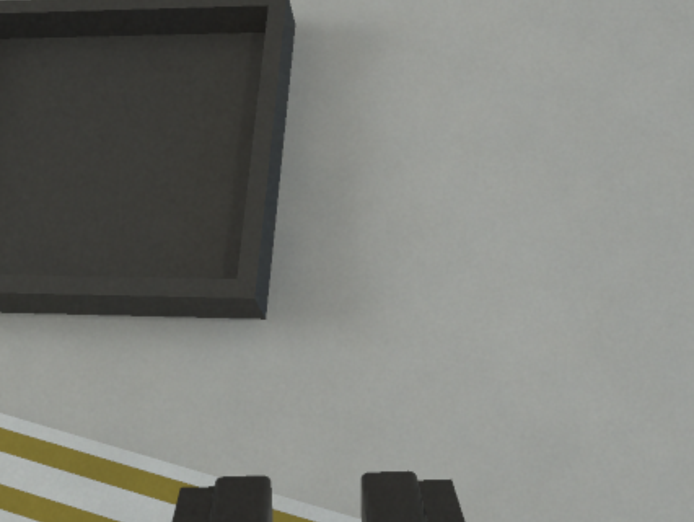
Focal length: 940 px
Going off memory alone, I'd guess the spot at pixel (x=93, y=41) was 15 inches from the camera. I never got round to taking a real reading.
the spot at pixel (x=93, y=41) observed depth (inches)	11.5
